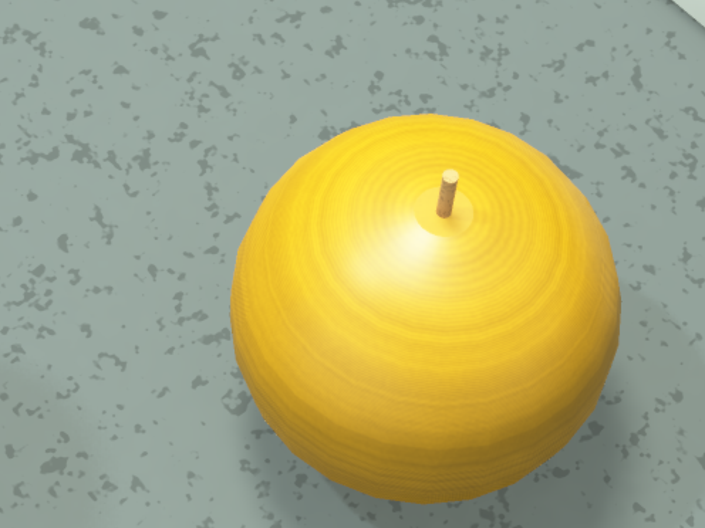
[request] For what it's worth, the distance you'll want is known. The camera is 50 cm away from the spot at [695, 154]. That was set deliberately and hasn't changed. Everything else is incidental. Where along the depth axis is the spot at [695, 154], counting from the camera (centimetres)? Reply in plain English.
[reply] The answer is 50 centimetres.
